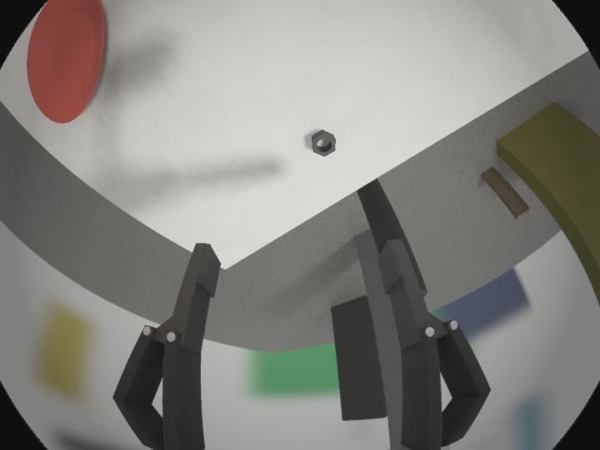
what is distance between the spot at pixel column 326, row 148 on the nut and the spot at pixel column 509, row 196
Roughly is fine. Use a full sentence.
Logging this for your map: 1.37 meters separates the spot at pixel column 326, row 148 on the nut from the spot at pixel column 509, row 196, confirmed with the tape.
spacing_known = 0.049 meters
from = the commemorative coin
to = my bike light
Taking depth into account, the spot at pixel column 326, row 148 on the nut and the spot at pixel column 509, row 196 are 1.37 meters apart.
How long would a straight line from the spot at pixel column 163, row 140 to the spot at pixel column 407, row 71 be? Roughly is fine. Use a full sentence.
Going straight from the spot at pixel column 163, row 140 to the spot at pixel column 407, row 71 covers 0.22 meters.
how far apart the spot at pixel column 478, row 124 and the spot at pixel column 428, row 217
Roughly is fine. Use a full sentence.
The vector from the spot at pixel column 478, row 124 to the spot at pixel column 428, row 217 has a length of 0.72 meters.
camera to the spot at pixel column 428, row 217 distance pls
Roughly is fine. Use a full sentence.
The depth of the spot at pixel column 428, row 217 is 1.28 meters.
